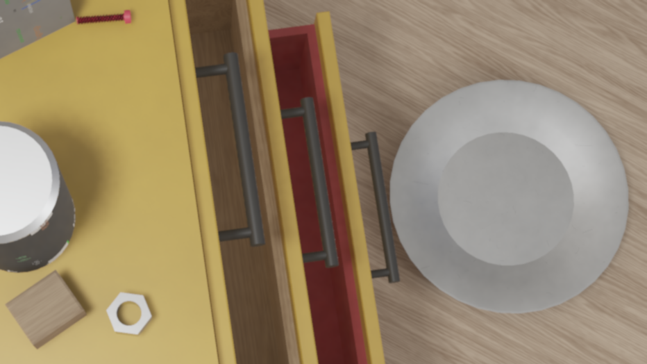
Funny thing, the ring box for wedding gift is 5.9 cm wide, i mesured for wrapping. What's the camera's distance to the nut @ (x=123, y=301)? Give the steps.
Physical span ≈ 2.5 cm
Endpoints: (111, 321), (147, 307)
Span in pixels = √((147 − 111)² + (321 − 307)²) = 39 px
Focal length ≈ 1350 px
Depth = focal length × physical span ÷ span in pixels = 1350 × 2.5 ÷ 39 = 86.5 cm
